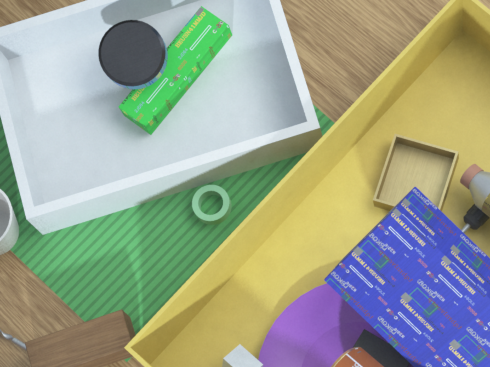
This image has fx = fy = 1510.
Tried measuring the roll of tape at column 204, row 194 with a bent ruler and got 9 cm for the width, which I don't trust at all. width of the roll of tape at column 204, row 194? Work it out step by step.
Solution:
Distance ≈ 190.7 cm
Endpoints: (195, 213), (228, 196)
Size in the image = √((228 - 195)² + (213 - 196)²) = 37 px
Actual size = distance × size in the image / focal length = 190.7 × 37 / 1510 = 4.7 cm
